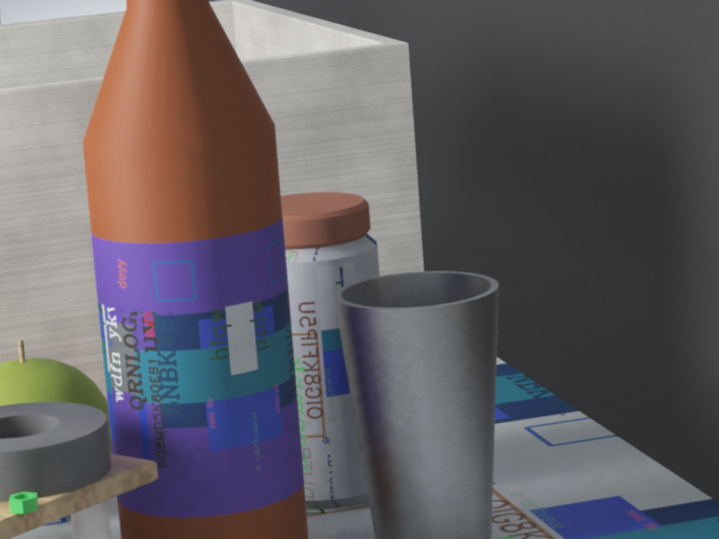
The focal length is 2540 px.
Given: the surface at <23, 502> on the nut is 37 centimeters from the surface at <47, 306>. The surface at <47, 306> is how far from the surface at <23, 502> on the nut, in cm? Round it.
37
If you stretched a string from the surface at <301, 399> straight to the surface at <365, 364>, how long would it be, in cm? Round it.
9
